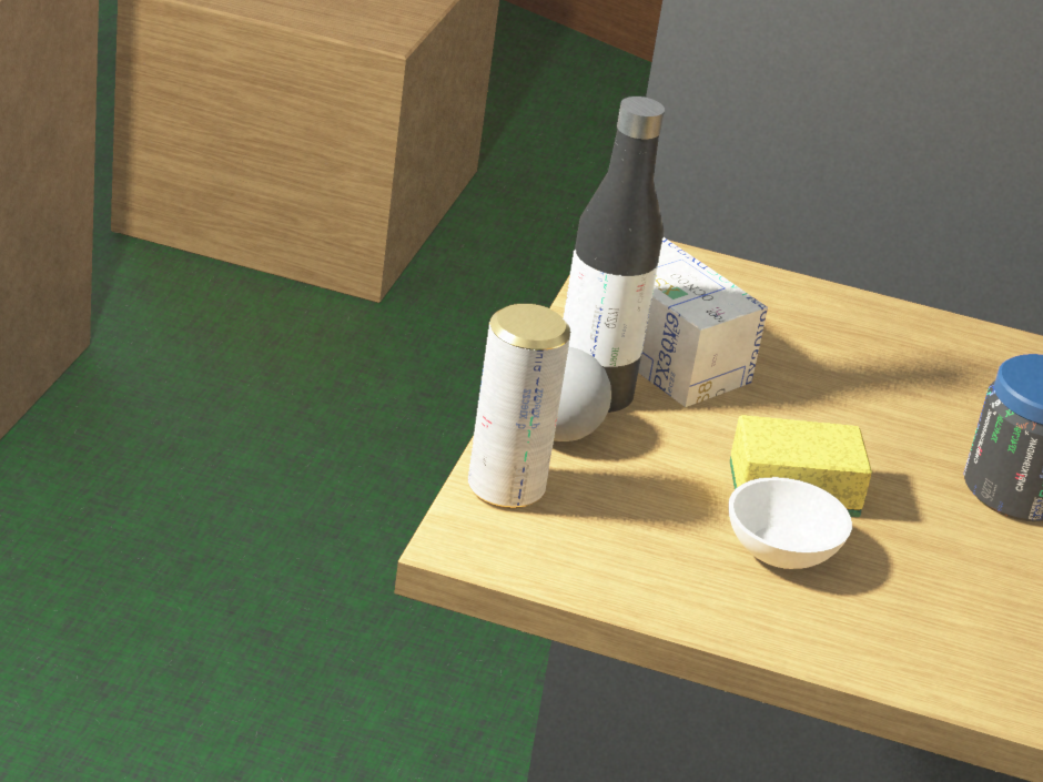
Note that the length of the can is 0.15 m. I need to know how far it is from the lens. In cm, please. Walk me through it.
Real size ≈ 15.0 cm (your figure)
Edge pixels: (501, 507), (534, 304)
Size in the image = sqrt((534 - 501)^2 + (507 - 304)^2) = 206 px
Focal length ≈ 2210 px
Depth = focal length * real size / size in the image = 2210 * 15.0 / 206 = 160.9 cm
